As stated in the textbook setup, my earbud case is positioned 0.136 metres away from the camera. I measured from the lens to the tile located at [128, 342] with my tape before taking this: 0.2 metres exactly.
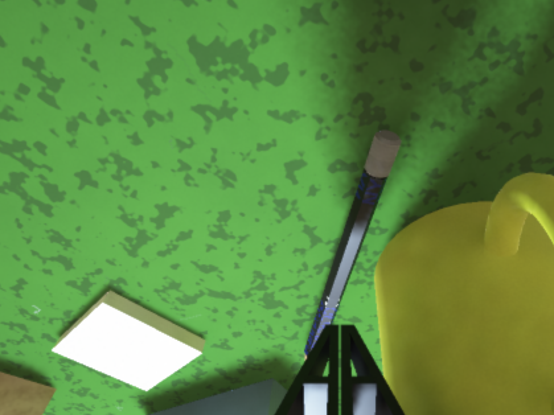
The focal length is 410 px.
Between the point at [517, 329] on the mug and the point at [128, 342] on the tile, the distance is 0.167 metres.
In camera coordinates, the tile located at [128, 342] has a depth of 0.2 metres.
